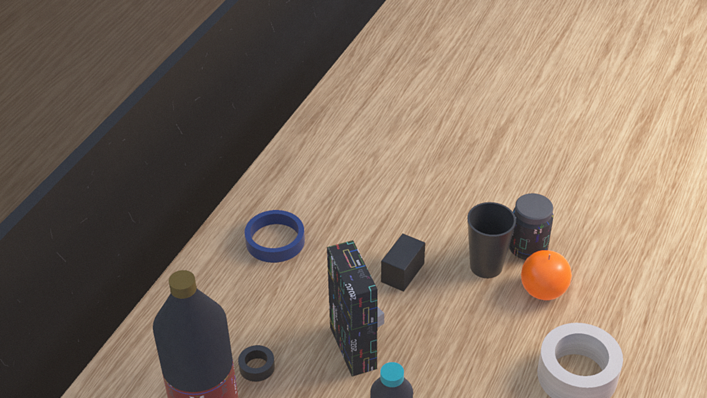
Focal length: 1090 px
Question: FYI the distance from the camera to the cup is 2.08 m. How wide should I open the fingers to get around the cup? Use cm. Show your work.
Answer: Depth = 208.0 cm (from the question)
Edges: (468, 240), (510, 240)
Size in pixels = 510 - 468 = 42 px
True size = depth * size in pixels / focal length = 208.0 * 42 / 1090 = 8.0 cm
